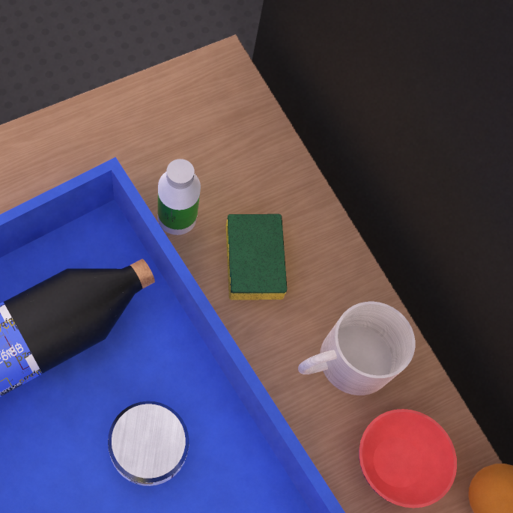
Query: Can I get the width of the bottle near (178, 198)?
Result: approximately 4.5 centimeters
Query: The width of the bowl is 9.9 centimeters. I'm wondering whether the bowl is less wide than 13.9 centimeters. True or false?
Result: true
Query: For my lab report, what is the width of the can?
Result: approximately 8.3 centimeters
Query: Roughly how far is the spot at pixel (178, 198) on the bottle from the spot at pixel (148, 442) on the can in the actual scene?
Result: approximately 26.7 centimeters
